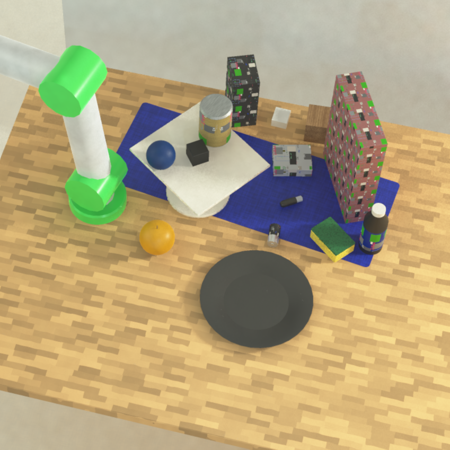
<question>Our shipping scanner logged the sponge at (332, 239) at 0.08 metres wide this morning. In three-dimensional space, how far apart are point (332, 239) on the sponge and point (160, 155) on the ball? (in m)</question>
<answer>I get 0.53 metres.</answer>
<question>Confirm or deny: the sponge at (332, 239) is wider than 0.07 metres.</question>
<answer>yes</answer>
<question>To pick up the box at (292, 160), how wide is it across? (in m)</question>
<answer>0.11 metres wide.</answer>
